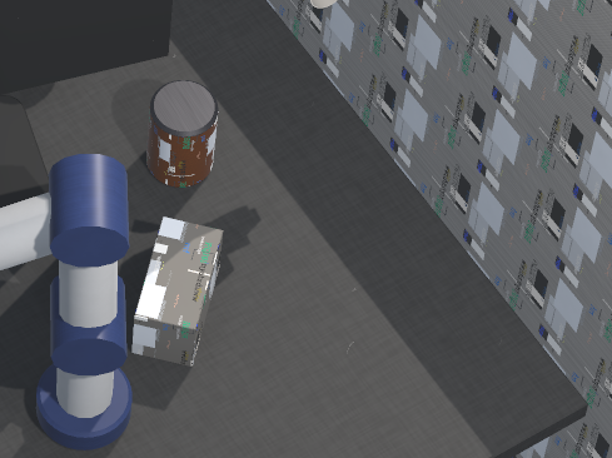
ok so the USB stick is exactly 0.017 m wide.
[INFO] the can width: 0.07 m
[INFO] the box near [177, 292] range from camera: 3.99 m
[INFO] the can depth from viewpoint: 4.08 m
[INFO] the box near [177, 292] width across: 0.07 m
